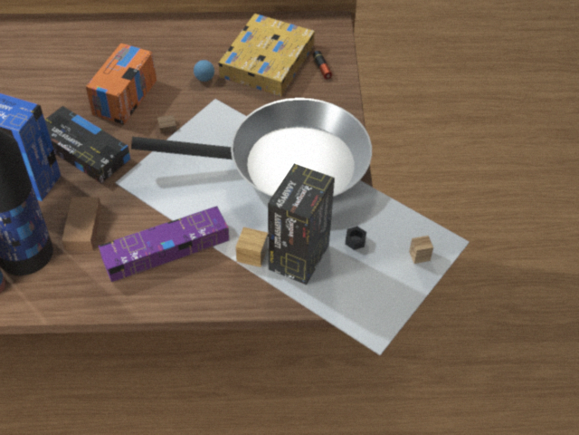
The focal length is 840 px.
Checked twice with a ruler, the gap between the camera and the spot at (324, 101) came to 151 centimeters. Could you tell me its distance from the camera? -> 151 centimeters
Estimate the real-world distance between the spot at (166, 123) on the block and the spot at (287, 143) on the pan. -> about 22 centimeters
